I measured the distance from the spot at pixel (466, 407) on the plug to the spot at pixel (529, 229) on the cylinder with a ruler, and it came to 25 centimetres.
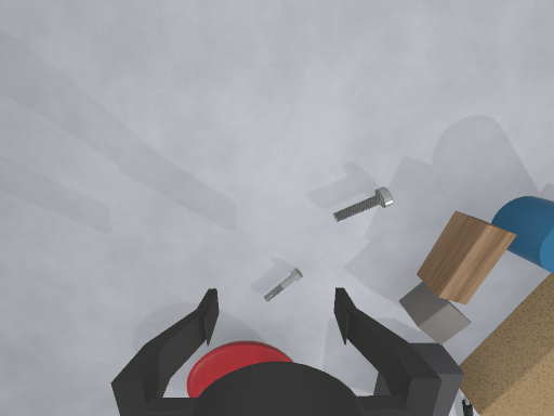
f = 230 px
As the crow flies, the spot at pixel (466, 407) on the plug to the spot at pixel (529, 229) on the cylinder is 25 centimetres.
